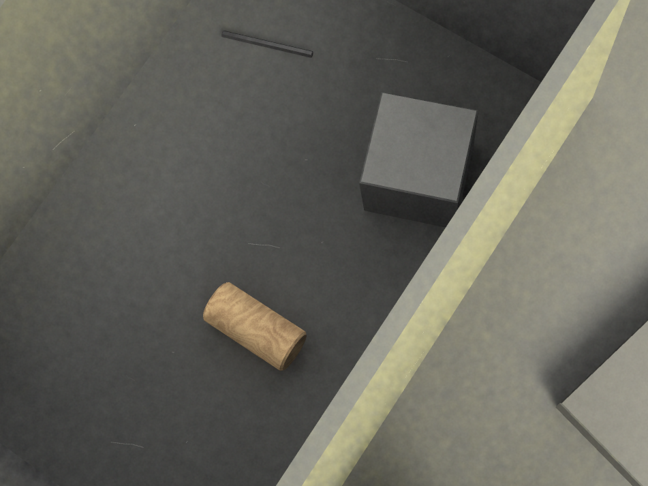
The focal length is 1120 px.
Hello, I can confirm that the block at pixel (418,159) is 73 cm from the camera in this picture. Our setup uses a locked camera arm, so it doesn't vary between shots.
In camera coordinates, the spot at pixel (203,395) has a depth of 77 cm.
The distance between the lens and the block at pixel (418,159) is 73 cm.
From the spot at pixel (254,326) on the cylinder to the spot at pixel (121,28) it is 23 cm.
